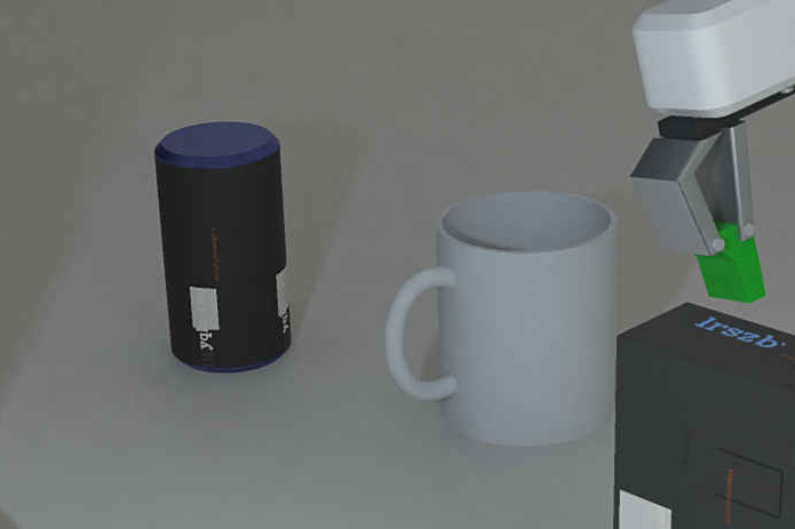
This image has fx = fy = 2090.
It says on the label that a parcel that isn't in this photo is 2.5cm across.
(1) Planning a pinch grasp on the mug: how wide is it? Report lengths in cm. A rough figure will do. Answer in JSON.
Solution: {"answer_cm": 11}
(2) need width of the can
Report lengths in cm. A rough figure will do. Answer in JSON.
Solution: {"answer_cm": 6}
